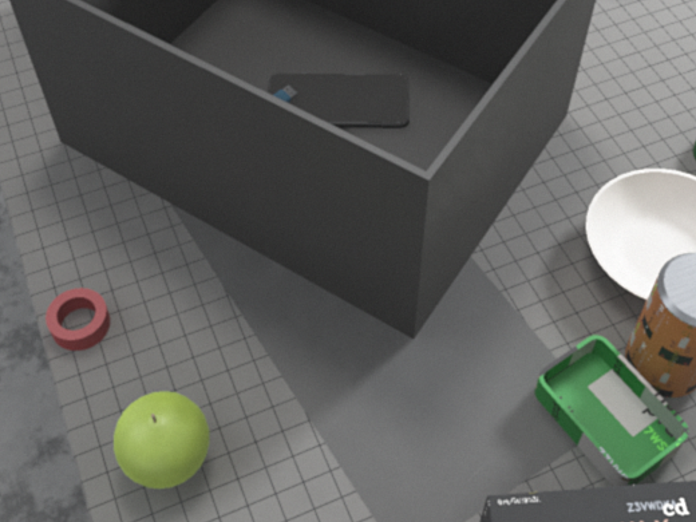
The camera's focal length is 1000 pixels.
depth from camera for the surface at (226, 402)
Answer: Approximately 82.1 cm
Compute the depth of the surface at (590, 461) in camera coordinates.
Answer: Approximately 79.1 cm
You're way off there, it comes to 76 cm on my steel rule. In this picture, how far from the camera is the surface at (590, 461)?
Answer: 76 cm
